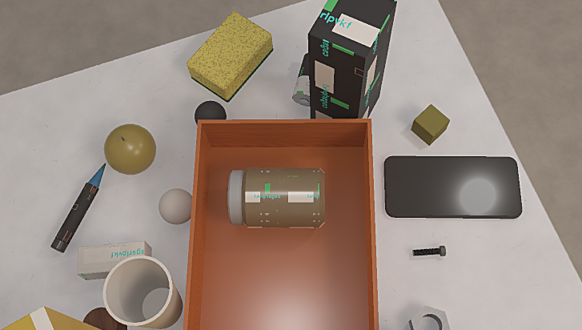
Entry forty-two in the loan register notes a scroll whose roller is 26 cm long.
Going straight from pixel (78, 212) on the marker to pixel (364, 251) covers 34 cm.
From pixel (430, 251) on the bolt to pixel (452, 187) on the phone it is 9 cm.
